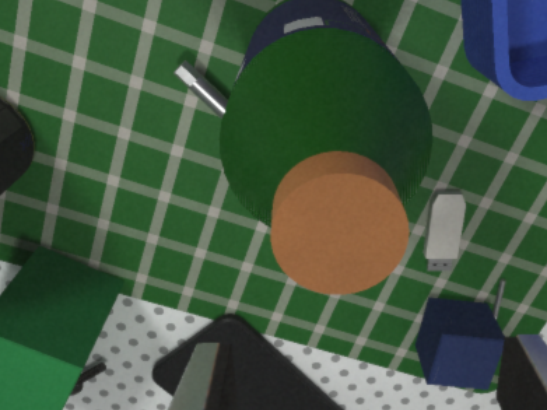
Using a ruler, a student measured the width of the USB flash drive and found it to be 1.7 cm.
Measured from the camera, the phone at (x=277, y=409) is 38.2 cm away.
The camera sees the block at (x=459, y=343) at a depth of 31.6 cm.
